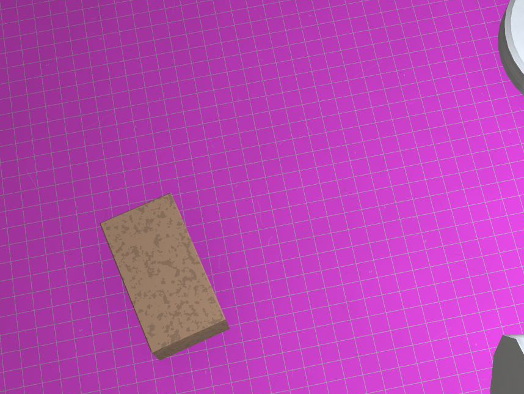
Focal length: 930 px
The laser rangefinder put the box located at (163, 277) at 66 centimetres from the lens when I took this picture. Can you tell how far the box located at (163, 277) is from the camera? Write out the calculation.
Depth ≈ 66.0 cm (as stated)
There's nothing to calculate: the depth is 66.0 cm.
